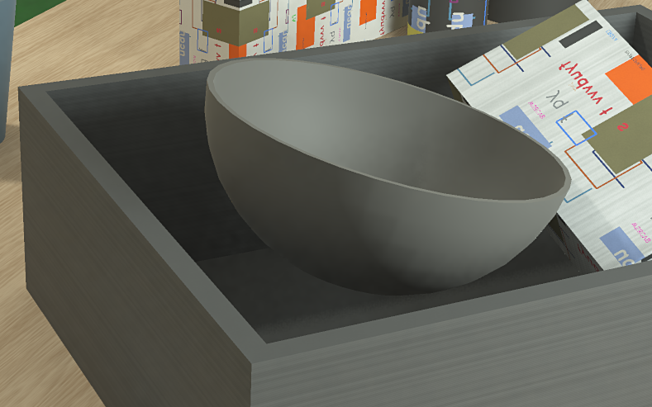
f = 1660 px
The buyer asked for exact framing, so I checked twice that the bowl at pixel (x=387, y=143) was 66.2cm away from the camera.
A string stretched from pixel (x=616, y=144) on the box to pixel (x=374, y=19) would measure 35.9cm.
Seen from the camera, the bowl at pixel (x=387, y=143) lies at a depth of 66.2cm.
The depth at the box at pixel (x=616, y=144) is 63.3cm.
